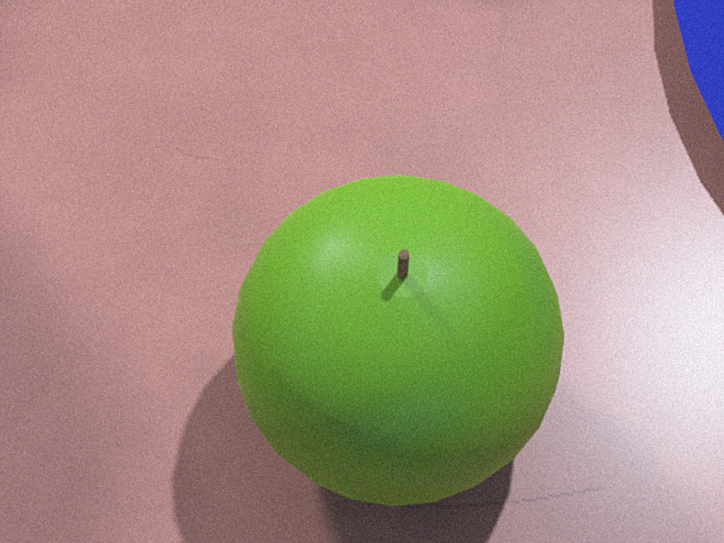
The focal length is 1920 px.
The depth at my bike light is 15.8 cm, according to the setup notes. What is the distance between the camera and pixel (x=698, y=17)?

52.9 cm

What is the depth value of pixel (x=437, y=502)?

48.3 cm

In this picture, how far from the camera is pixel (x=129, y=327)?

50.3 cm

